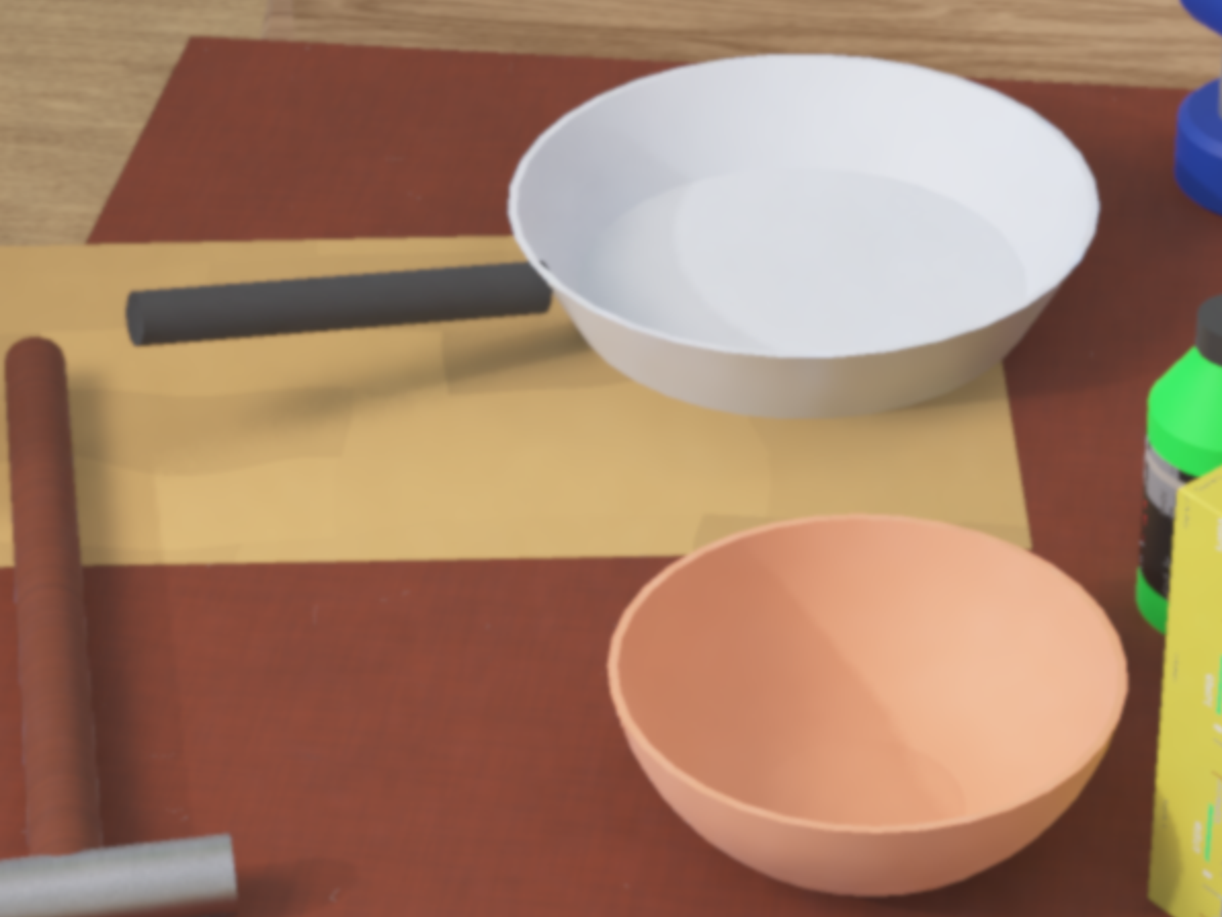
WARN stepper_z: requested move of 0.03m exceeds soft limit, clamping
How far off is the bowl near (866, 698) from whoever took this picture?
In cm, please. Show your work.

Physical span ≈ 16.8 cm
Edges: (616, 705), (1120, 705)
Span in pixels = 1120 - 616 = 504 px
Focal length ≈ 3850 px
Distance = focal length * physical span / span in pixels = 3850 * 16.8 / 504 = 128.3 cm
